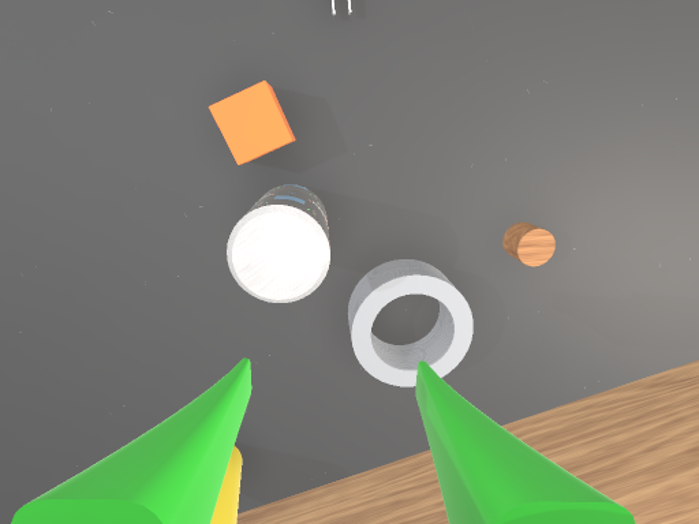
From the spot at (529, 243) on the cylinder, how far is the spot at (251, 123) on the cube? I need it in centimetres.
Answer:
25.7 centimeters.
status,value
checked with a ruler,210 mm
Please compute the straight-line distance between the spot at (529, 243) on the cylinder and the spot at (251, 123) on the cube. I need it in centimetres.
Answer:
21 centimeters.
